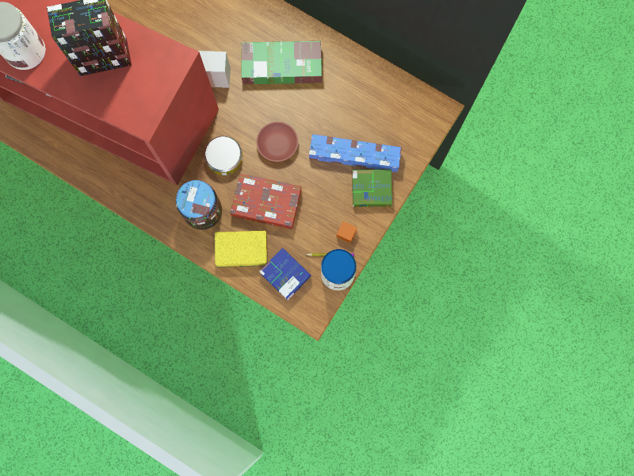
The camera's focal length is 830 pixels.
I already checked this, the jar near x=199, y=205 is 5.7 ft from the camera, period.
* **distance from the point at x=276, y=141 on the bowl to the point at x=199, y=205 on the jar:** 0.9 ft.
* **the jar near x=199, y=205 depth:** 5.7 ft.
